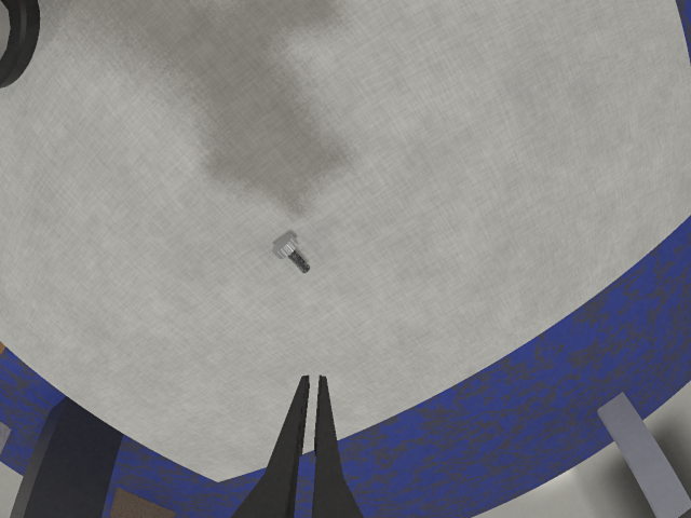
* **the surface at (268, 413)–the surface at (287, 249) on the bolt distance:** 23.7 cm
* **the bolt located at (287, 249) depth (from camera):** 25.5 cm
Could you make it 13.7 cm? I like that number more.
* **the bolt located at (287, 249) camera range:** 25.5 cm
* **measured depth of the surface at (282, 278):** 28.9 cm
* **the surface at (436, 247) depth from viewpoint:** 29.1 cm
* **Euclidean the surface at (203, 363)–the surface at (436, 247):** 25.3 cm
